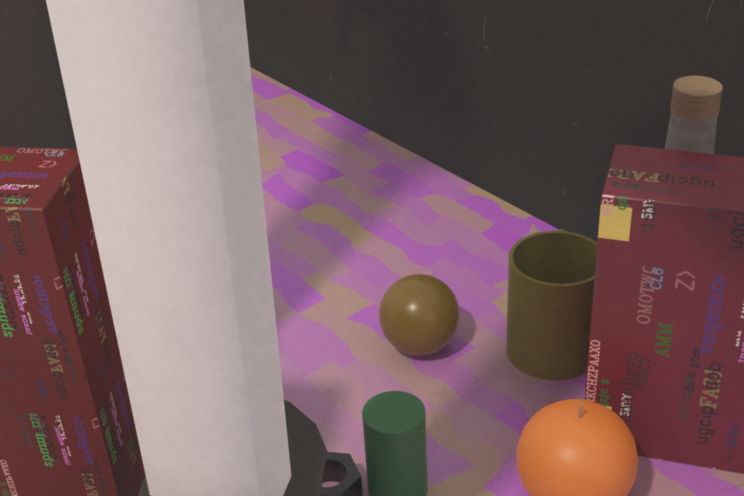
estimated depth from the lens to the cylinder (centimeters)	66.6
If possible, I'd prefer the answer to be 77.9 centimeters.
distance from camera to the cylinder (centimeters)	66.6
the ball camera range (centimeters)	78.7
